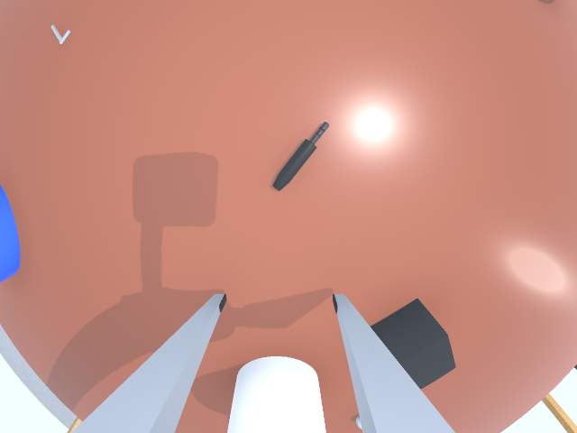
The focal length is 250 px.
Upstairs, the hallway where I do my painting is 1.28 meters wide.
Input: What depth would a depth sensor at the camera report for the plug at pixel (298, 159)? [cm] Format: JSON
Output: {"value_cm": 12.7}
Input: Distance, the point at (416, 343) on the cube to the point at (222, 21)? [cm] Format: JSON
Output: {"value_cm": 22.4}
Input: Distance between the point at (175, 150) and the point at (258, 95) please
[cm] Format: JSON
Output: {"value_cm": 5.6}
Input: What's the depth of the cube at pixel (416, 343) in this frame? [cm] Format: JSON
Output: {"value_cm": 12.7}
